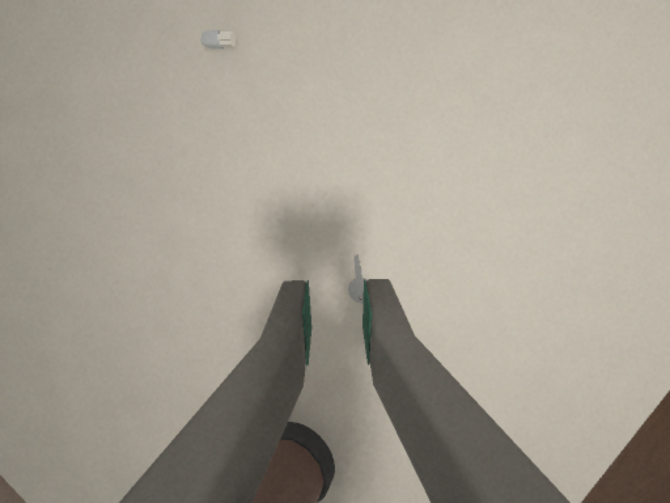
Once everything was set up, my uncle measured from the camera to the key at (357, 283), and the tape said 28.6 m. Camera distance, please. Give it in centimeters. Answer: Roughly 28.6 centimetres. The 28.6 m figure must have the wrong number or unit.
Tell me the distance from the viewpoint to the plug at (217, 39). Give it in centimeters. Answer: approximately 29.2 centimetres
